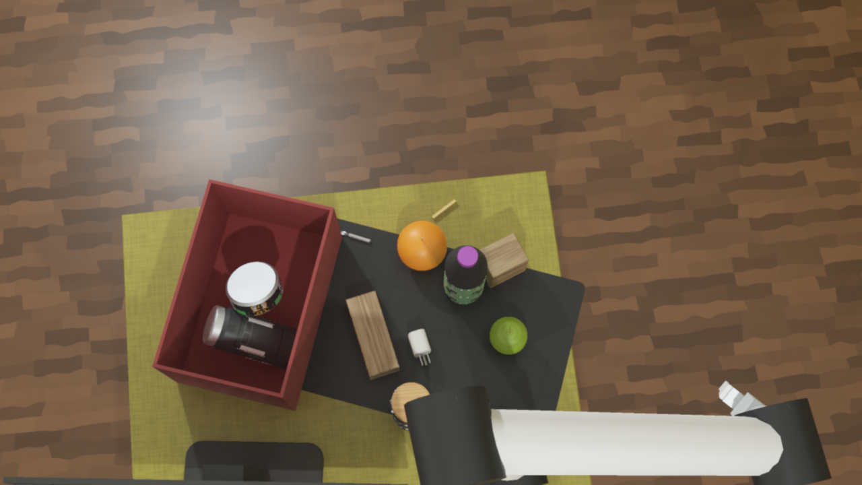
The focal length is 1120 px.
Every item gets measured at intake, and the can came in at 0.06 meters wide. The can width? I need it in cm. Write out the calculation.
Real span = 6.0 cm (your figure)
There's nothing to calculate: the width is 6.0 cm.
